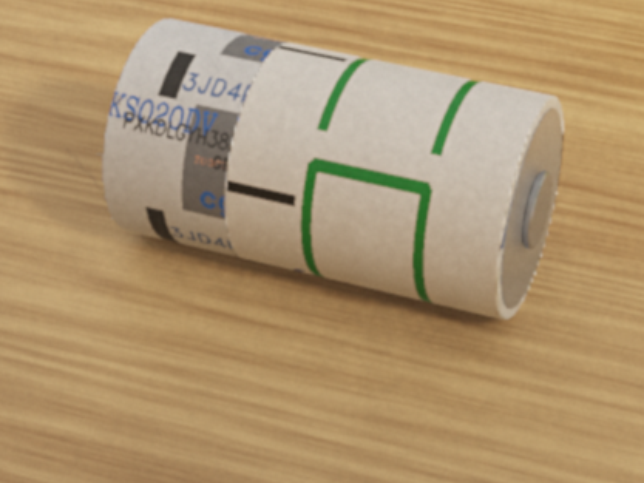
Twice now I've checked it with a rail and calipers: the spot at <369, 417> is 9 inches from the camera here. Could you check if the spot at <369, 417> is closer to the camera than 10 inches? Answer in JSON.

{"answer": true}

